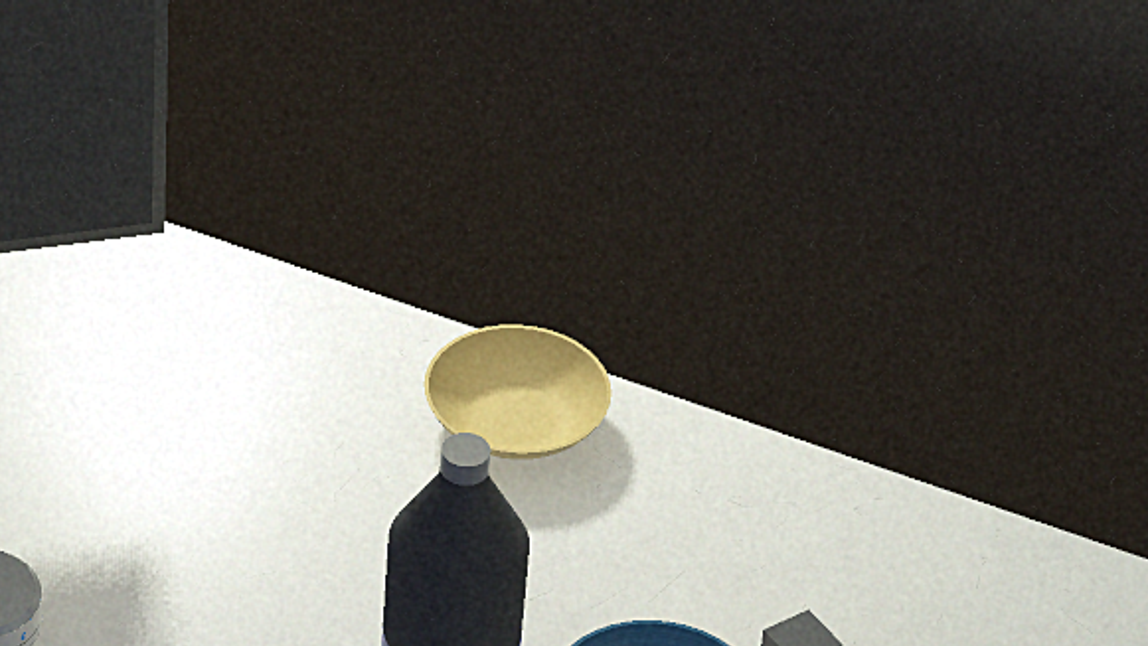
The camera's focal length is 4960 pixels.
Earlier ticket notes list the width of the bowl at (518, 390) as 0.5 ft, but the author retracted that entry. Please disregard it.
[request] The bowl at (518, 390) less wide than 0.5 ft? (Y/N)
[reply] Y
